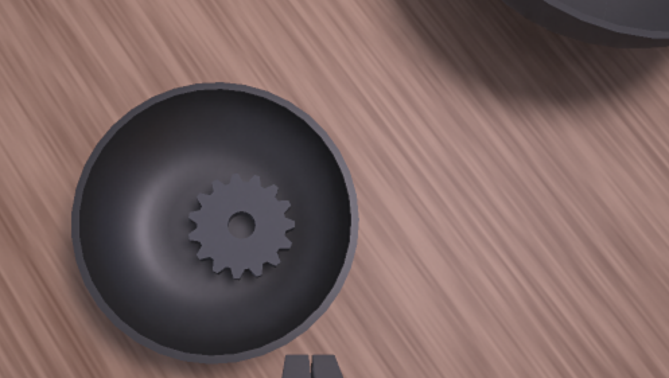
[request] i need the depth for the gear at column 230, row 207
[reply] about 233 mm
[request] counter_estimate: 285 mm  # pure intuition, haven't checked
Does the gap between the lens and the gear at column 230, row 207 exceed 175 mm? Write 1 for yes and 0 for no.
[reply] 1
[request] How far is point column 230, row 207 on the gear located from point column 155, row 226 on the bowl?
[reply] about 34 mm
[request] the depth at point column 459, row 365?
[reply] about 244 mm
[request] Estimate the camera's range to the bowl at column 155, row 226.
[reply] about 235 mm
